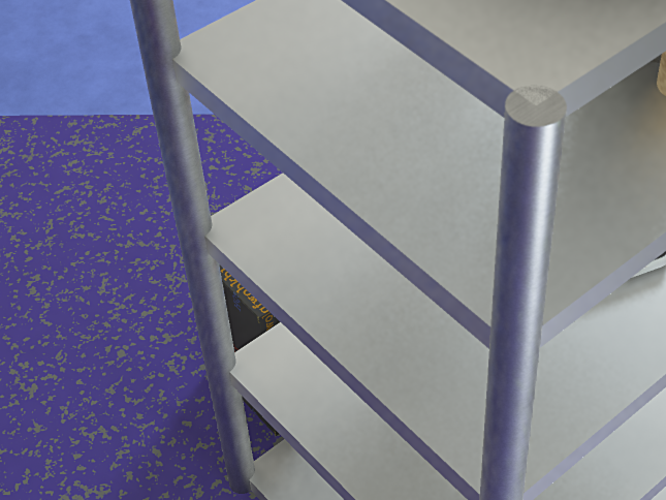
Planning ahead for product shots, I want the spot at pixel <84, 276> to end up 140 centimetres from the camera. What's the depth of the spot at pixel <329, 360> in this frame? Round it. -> Roughly 74 centimetres.
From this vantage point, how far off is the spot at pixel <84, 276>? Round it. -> About 118 centimetres from the camera.
